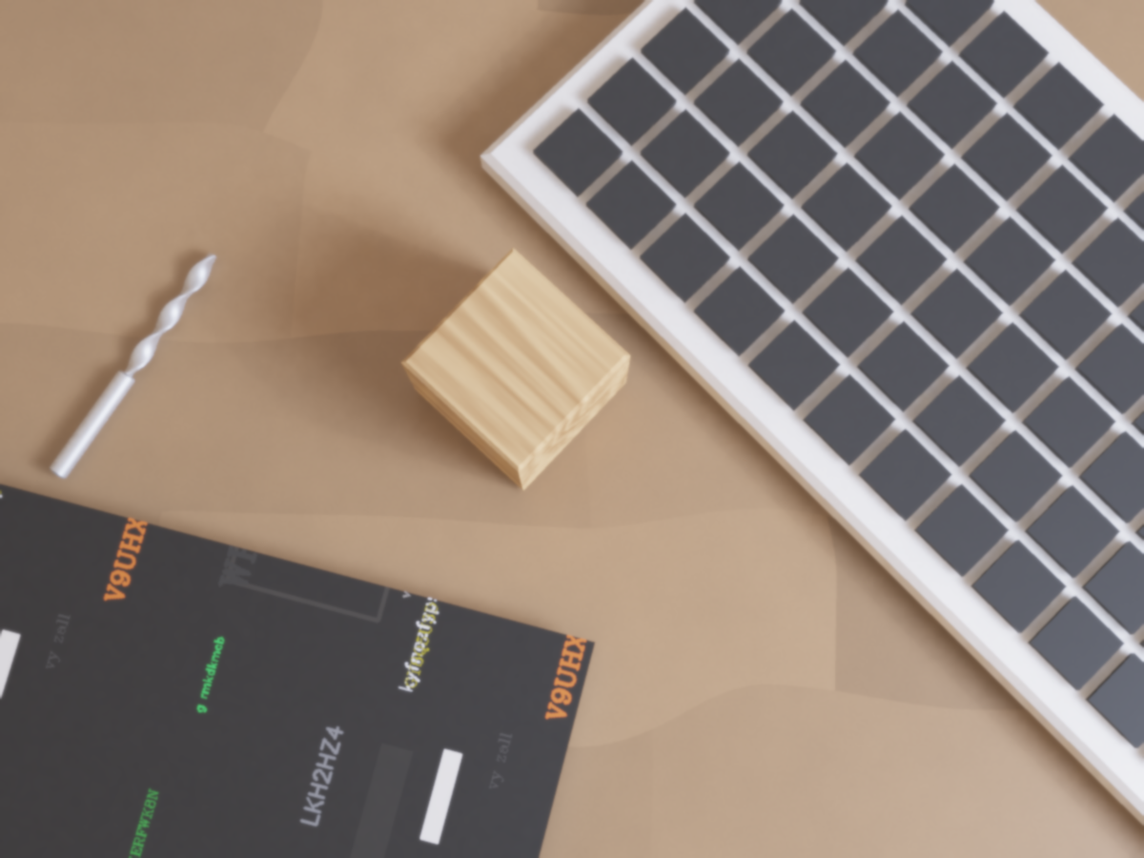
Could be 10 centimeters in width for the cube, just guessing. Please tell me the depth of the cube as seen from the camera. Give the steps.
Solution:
True size ≈ 4.3 cm
Edge pixels: (455, 308), (581, 428)
Size in pixels = √((581 - 455)² + (428 - 308)²) = 174 px
Focal length ≈ 1740 px
Distance = focal length × true size / size in pixels = 1740 × 4.3 / 174 = 43.0 cm
